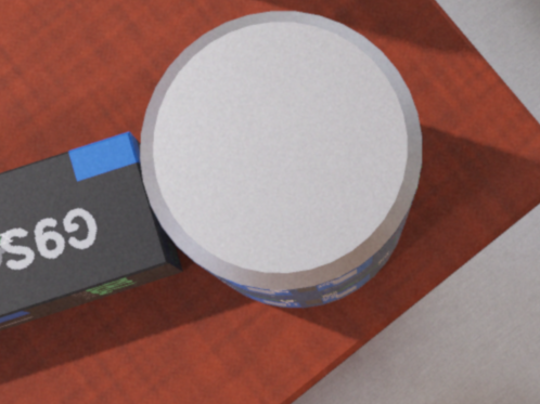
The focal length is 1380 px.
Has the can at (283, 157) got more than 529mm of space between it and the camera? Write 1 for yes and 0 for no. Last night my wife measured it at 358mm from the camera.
0
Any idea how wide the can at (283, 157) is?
around 73mm
